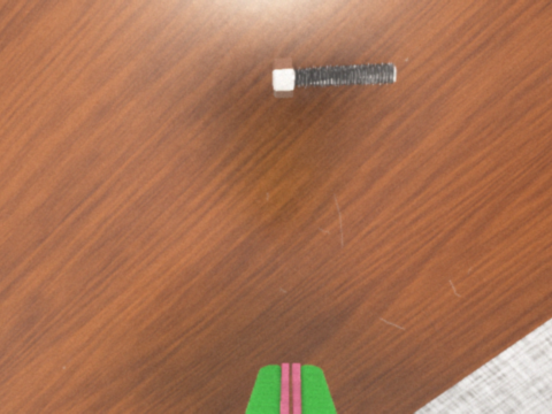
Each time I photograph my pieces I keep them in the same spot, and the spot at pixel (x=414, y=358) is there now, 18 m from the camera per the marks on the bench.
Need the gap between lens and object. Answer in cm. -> 18 m can't be right. It looks like about 18 centimeters.
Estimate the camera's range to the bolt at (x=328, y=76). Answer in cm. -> Estimated at 13.9 centimeters.
